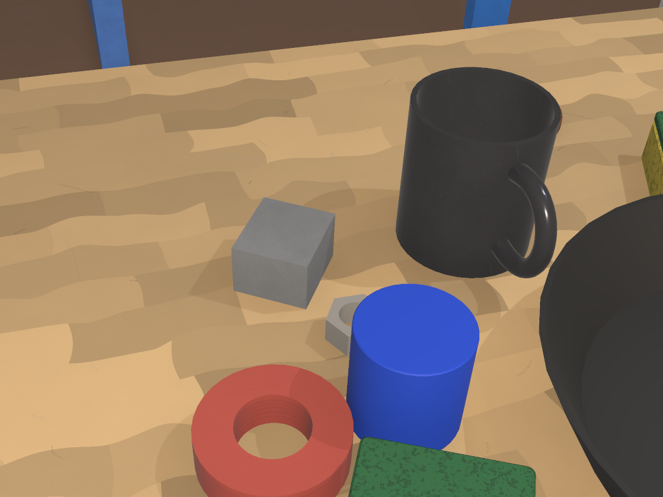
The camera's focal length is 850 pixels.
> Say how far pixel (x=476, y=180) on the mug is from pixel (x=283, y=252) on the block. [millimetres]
98 mm
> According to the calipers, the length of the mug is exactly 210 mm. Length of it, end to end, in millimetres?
210 mm
